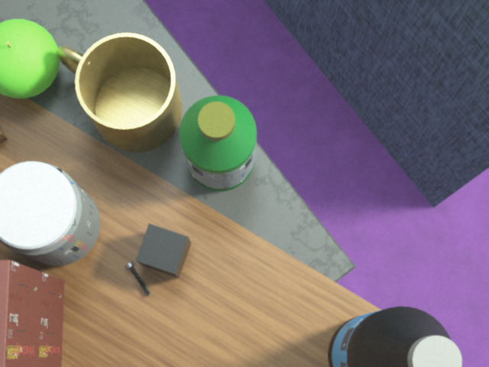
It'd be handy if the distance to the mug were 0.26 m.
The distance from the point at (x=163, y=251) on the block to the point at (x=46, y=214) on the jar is 0.12 m.
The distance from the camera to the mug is 0.879 m.
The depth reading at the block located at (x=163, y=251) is 0.804 m.
